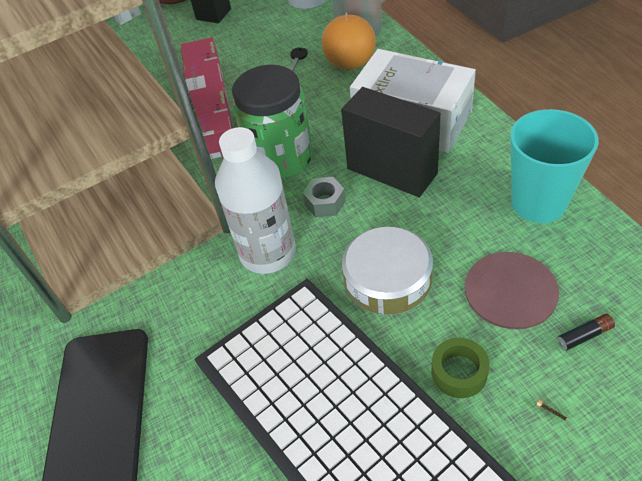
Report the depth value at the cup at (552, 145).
64.4cm
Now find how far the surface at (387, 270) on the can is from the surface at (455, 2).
191.4cm
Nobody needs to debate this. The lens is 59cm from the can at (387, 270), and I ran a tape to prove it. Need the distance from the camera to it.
59cm
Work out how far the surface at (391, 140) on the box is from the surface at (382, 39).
28.7cm
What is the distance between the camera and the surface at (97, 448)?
54cm
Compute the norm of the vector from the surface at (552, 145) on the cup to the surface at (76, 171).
45cm
